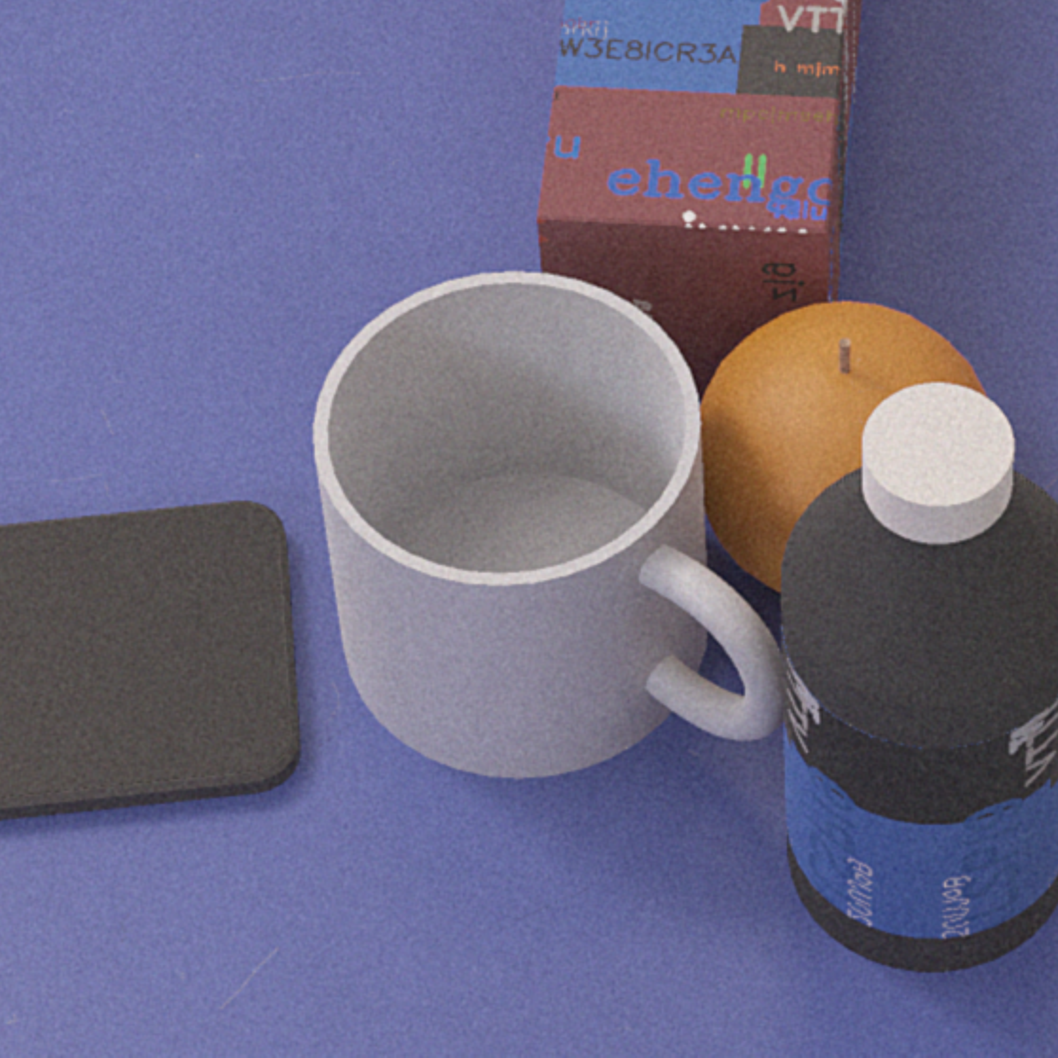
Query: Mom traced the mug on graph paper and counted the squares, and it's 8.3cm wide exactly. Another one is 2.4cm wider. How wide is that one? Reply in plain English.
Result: That comes to 10.7cm.
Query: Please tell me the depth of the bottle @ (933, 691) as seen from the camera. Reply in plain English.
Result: Depth: 99cm.
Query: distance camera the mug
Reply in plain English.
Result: The camera is 115.6cm from the mug.
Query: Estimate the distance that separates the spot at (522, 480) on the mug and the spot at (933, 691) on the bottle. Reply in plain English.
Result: 19.1cm
